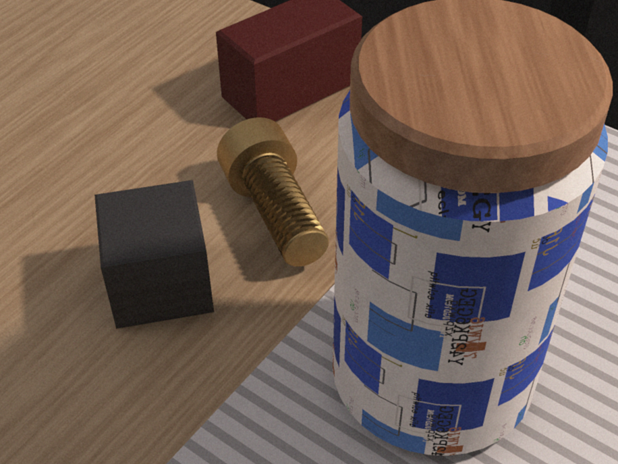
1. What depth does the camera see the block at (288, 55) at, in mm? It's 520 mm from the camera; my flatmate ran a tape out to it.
520 mm.
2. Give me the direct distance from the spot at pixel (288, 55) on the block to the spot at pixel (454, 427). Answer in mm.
241 mm.
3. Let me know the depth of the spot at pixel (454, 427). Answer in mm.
371 mm.
